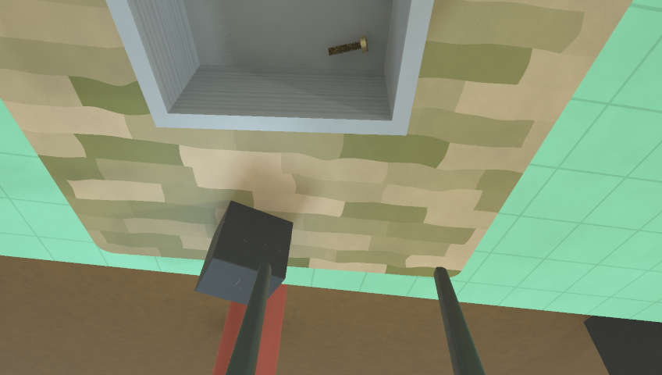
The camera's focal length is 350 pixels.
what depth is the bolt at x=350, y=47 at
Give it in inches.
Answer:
Looks like 6 inches.
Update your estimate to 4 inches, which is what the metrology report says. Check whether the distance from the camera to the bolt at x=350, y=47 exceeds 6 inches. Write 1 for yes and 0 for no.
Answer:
0
